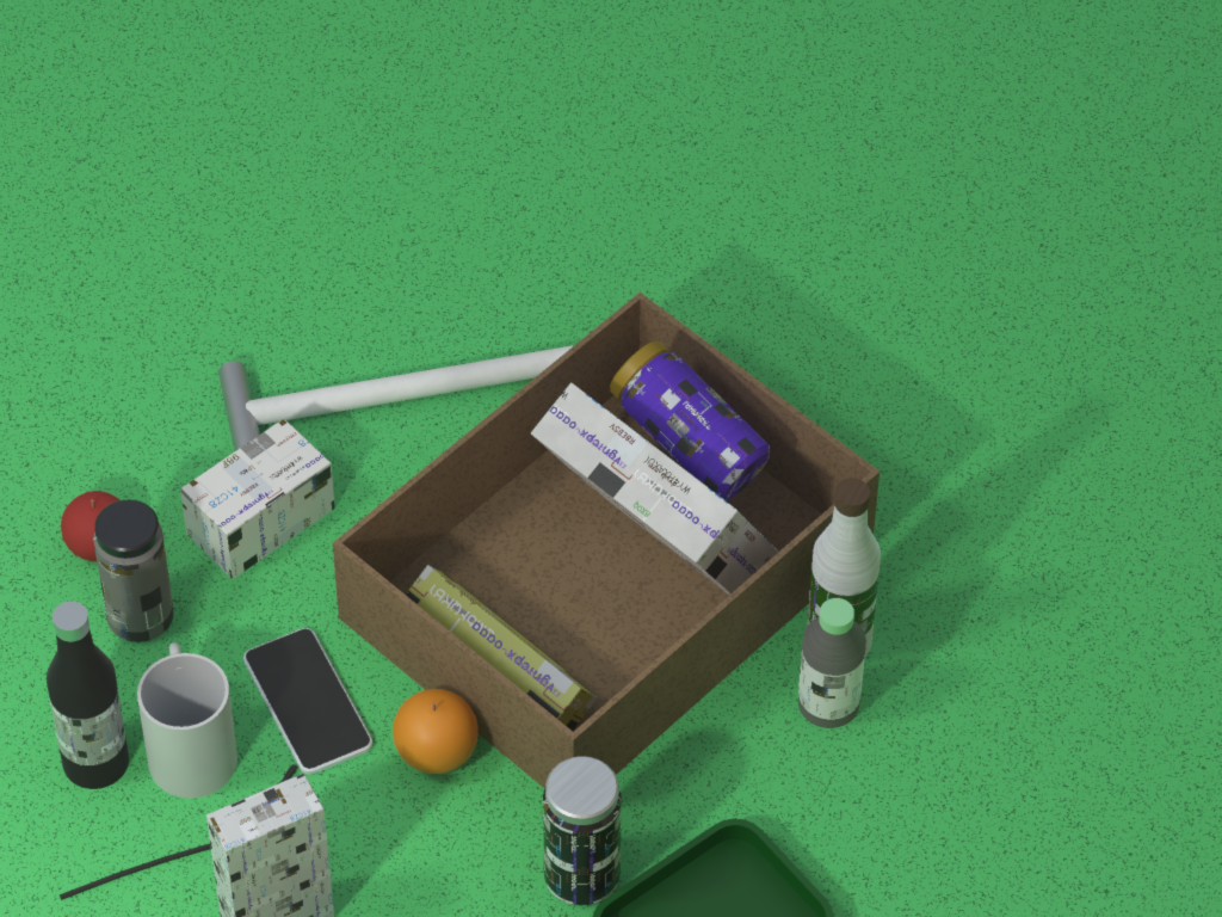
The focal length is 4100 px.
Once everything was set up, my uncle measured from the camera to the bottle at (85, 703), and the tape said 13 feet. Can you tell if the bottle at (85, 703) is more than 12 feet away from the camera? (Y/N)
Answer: Y
